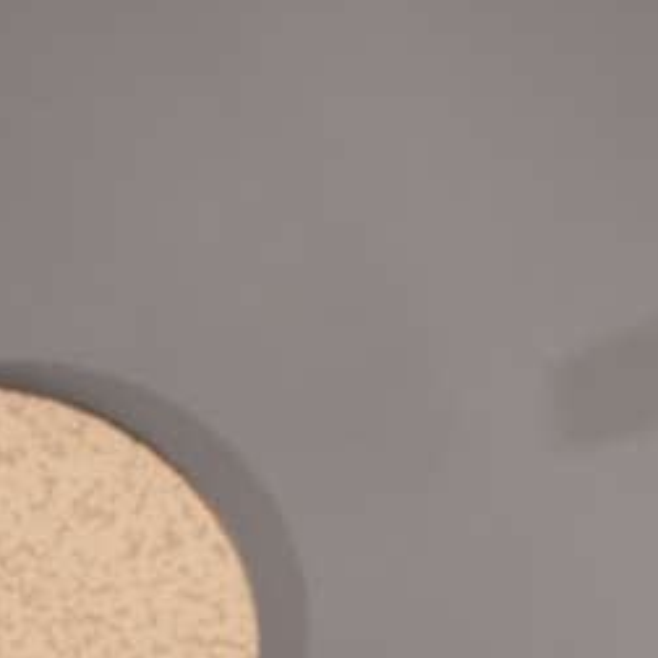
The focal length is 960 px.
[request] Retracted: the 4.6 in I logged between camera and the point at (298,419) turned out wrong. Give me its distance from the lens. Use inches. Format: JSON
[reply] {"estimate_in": 6.1}
